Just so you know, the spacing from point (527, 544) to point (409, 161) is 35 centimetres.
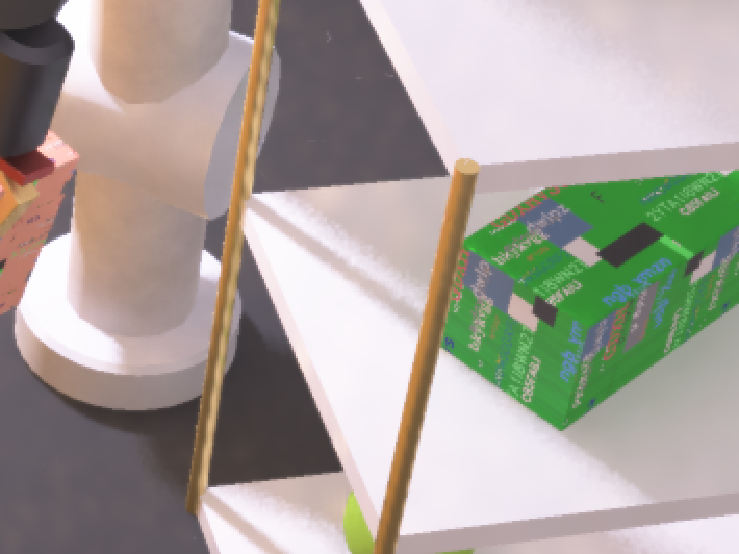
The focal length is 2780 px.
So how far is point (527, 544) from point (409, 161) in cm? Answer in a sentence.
The vector from point (527, 544) to point (409, 161) has a length of 35 centimetres.
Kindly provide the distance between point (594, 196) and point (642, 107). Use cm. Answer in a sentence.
Between point (594, 196) and point (642, 107), the distance is 18.8 centimetres.
